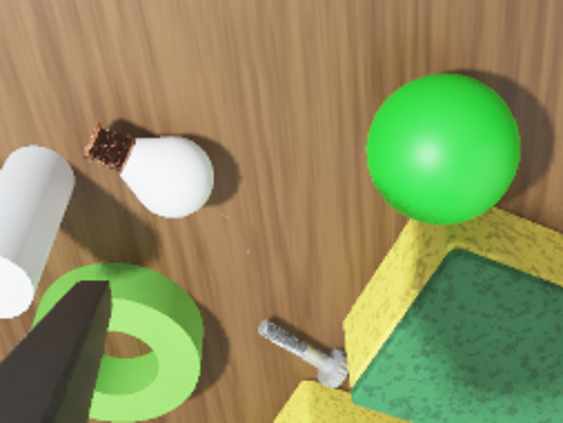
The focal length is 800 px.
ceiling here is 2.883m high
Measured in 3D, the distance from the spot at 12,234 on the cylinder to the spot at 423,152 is 0.111m.
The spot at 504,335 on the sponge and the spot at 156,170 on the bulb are 0.116m apart.
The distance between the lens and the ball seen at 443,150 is 0.207m.
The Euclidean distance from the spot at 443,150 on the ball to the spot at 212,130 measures 0.076m.
